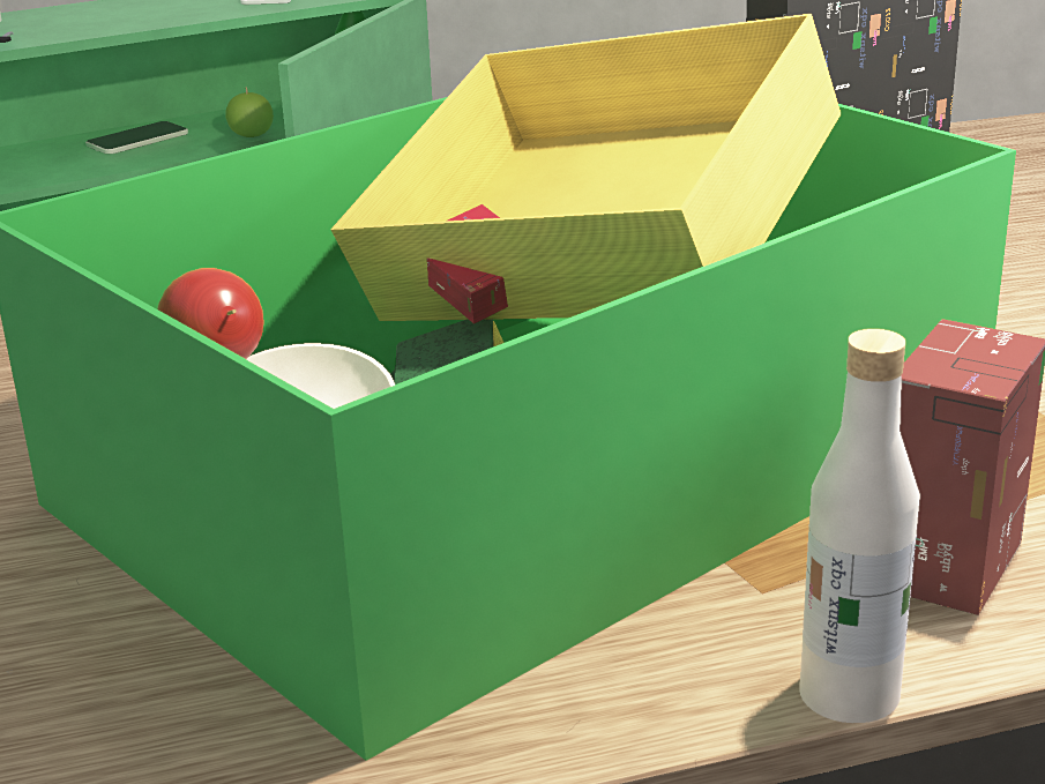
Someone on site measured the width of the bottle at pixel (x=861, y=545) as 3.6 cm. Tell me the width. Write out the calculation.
Physical size ≈ 3.6 cm (your figure)
So the width is 3.6 cm.
